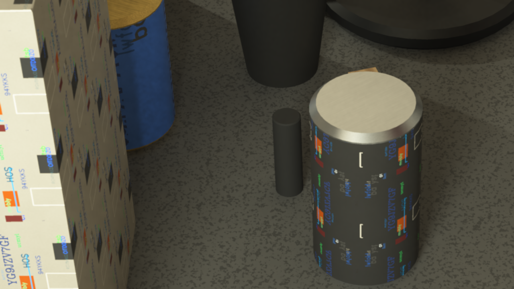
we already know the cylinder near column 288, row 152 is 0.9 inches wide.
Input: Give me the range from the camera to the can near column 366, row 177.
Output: 45.5 inches
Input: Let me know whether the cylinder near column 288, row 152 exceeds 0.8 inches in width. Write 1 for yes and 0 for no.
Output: 1
